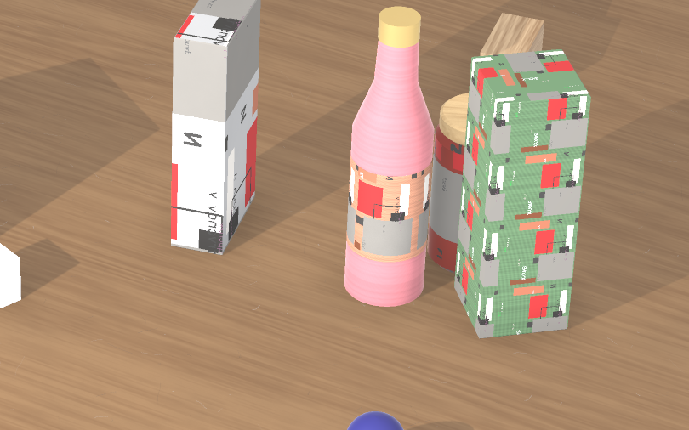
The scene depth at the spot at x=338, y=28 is 259 cm.
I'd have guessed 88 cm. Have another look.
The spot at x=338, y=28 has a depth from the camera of 259 cm.
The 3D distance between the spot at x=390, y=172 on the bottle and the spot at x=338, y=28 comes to 44 cm.
